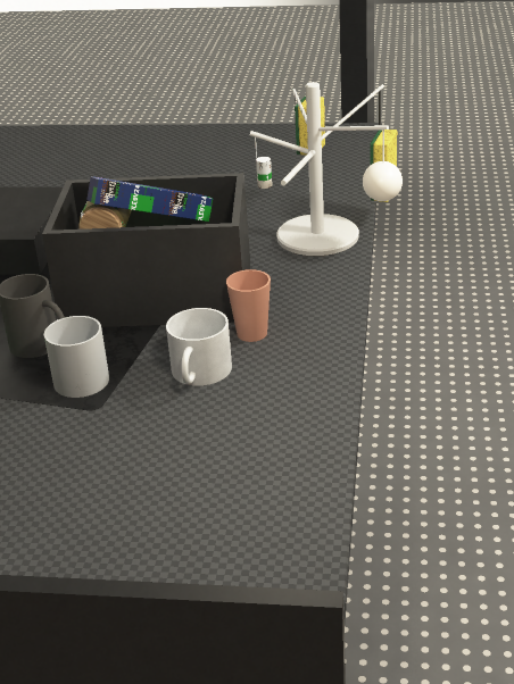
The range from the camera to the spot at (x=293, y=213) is 6.6 ft.
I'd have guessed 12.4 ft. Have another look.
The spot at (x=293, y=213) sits 6.6 ft from the camera.
